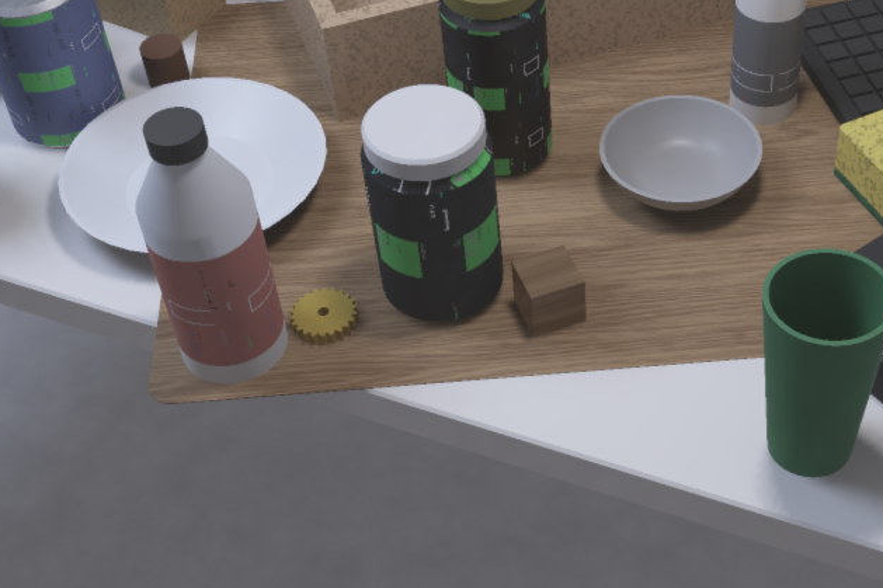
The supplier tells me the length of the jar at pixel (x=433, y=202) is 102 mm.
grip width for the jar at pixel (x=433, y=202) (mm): 53
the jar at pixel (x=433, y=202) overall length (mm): 102
